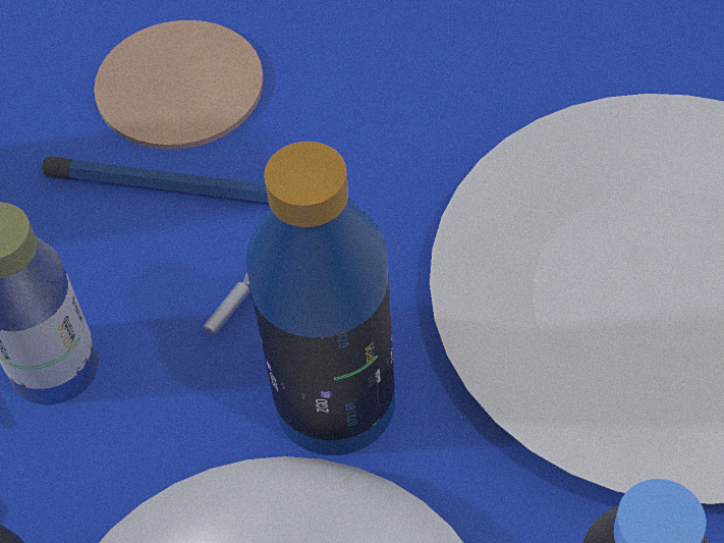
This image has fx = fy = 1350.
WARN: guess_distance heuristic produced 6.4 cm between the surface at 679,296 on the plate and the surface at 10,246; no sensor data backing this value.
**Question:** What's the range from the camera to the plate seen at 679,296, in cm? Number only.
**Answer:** 65.2

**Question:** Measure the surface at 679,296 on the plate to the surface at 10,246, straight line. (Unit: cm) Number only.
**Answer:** 31.3

